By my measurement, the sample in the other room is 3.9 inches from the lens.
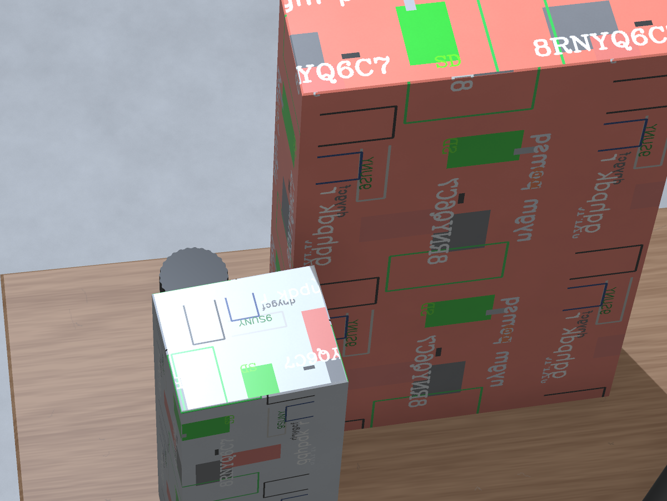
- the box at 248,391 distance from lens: 42.7 inches
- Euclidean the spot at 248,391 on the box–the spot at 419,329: 6.6 inches
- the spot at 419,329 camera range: 48.3 inches
